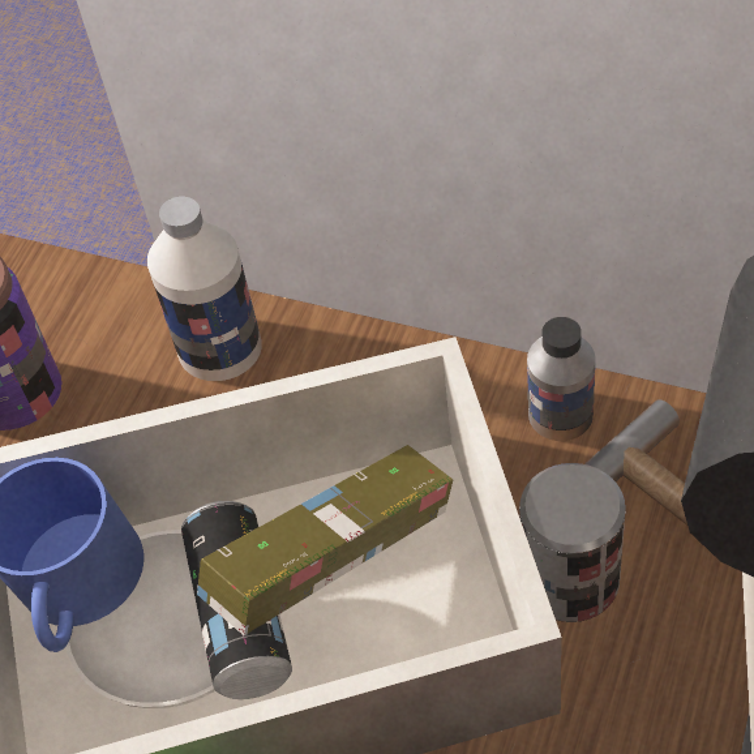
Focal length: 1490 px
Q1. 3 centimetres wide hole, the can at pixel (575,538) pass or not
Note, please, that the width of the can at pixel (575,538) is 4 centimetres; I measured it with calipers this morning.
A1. no

